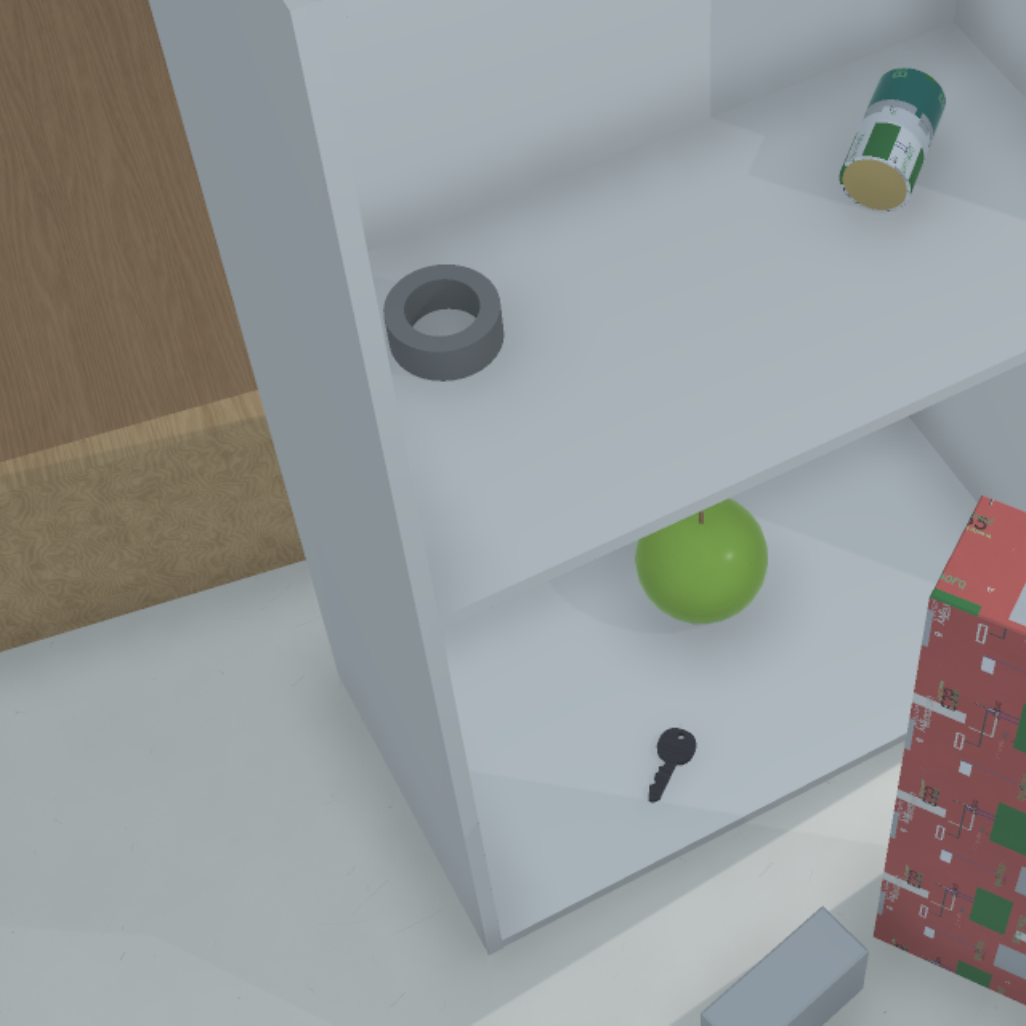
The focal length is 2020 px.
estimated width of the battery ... 1.2 inches
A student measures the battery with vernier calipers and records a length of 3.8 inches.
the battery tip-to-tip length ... 3.8 inches
